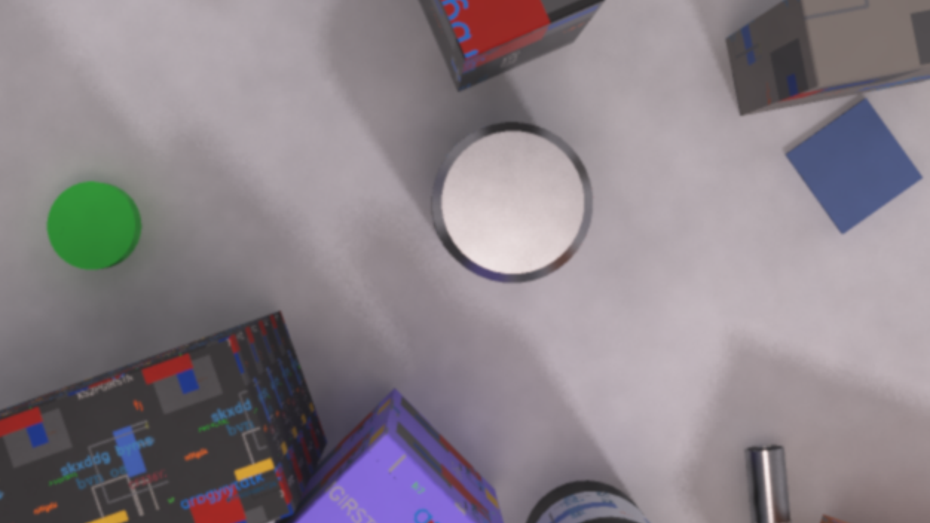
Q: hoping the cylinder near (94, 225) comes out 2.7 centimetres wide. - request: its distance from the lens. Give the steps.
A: True size ≈ 4.3 cm
Opposite edges: (48, 225), (140, 225)
Apparent size = 140 - 48 = 92 px
Focal length ≈ 1900 px
Distance from the camera = focal length · true size / apparent size = 1900 · 4.3 / 92 = 88.8 cm
